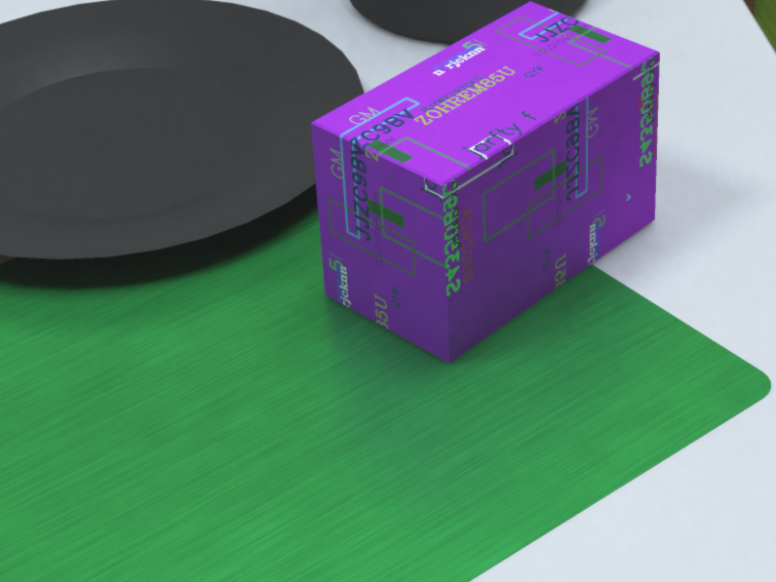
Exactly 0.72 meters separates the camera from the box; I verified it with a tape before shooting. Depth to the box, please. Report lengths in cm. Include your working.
Distance ≈ 72.0 cm (your figure)
So the depth is 72.0 cm.
